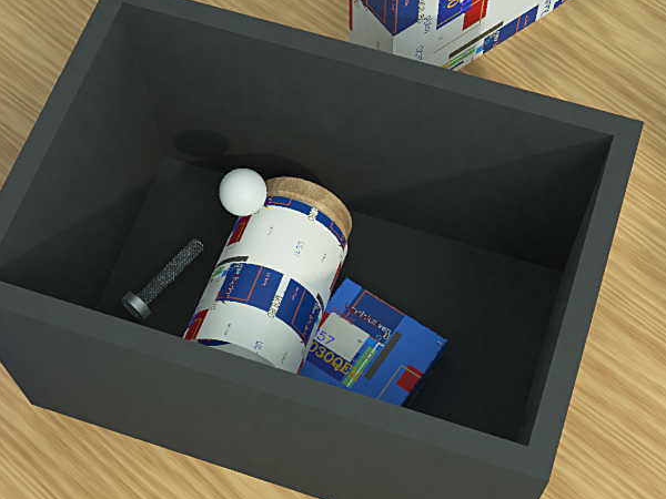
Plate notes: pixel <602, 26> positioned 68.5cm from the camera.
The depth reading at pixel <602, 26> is 68.5cm.
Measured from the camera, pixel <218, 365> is 45.5cm away.
